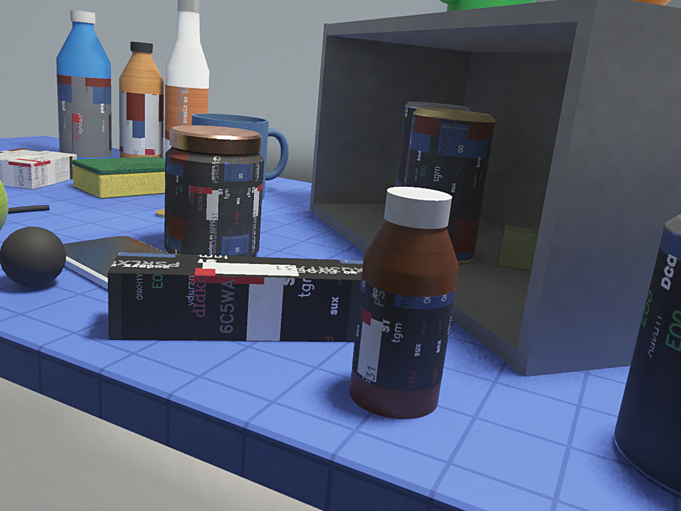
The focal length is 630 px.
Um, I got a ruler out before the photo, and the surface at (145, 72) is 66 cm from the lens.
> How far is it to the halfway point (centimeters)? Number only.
33
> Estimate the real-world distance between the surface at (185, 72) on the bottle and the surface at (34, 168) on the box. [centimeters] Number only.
19.6
